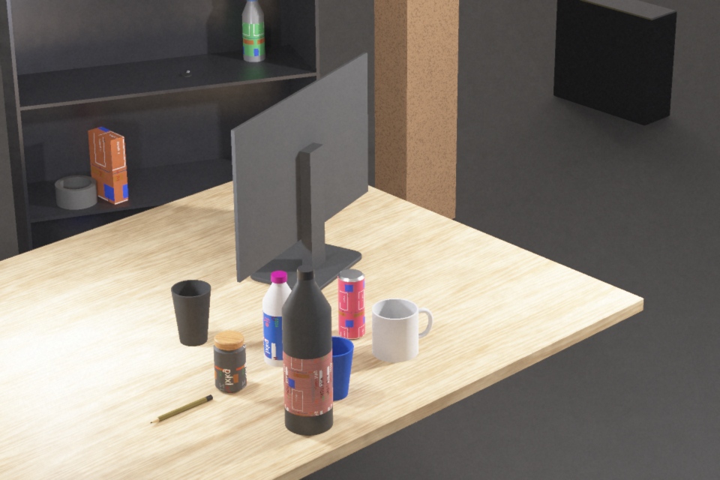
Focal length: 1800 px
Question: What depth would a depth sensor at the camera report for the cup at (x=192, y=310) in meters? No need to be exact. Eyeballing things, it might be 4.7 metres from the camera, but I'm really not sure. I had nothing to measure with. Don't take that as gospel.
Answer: 3.5

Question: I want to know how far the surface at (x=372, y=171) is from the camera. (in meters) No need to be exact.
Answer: 6

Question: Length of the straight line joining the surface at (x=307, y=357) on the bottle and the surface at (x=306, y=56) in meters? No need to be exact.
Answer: 1.4

